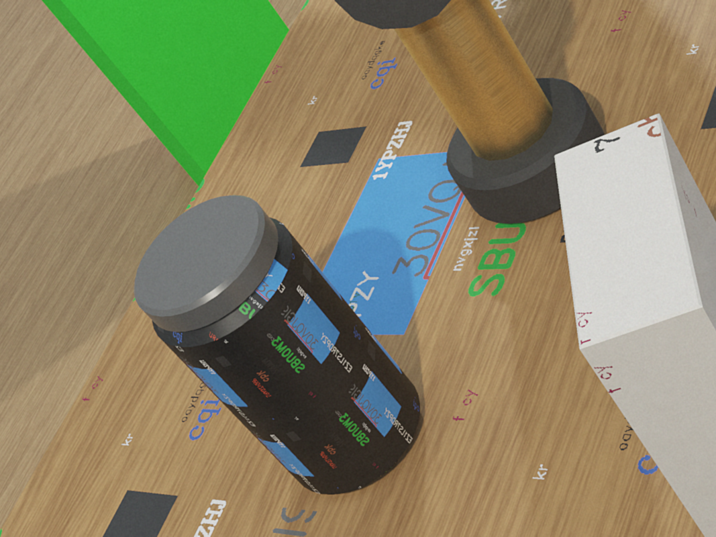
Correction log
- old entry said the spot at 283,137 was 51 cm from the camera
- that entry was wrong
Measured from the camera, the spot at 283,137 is 91.4 cm away.
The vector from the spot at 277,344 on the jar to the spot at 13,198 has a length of 207 cm.
